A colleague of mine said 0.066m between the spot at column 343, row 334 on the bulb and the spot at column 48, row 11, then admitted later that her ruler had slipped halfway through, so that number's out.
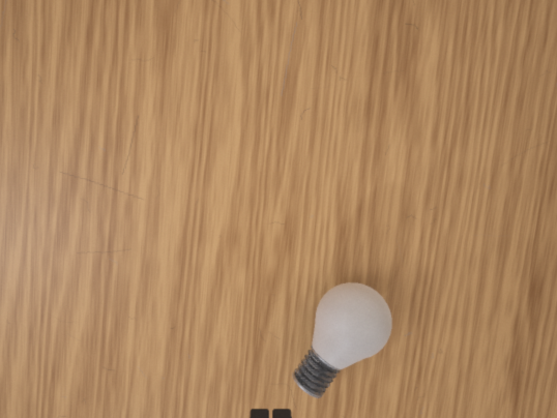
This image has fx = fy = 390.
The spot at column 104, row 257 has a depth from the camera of 0.187m.
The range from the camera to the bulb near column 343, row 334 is 0.161m.
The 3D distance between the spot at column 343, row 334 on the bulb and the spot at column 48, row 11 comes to 0.195m.
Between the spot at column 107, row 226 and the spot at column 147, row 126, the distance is 0.052m.
